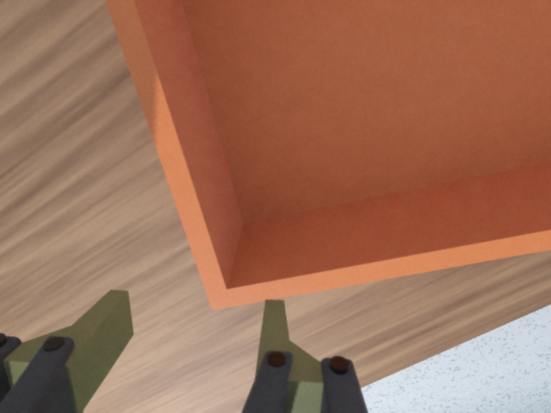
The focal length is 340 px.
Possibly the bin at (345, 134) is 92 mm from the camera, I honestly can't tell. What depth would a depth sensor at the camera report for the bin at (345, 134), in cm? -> Roughly 16.7 cm.
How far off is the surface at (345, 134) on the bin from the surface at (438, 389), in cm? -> About 18.4 cm apart.
